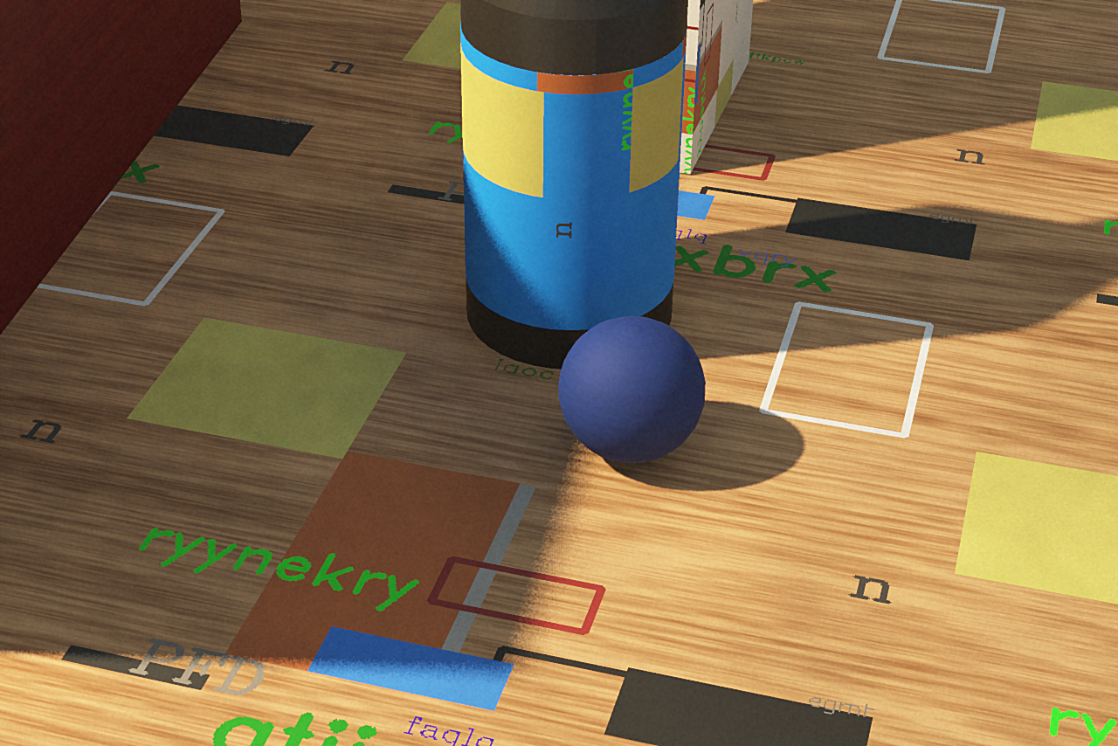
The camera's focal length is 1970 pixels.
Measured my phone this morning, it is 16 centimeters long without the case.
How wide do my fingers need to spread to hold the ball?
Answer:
Just about 4.1 centimeters.
